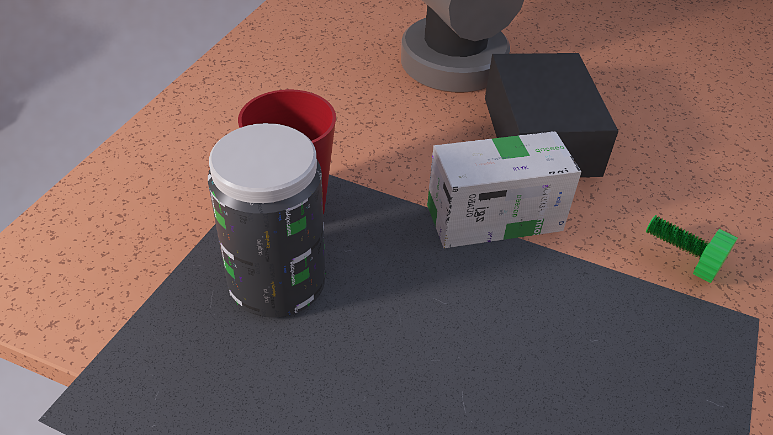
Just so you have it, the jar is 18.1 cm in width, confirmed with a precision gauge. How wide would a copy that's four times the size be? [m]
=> 0.724 m.
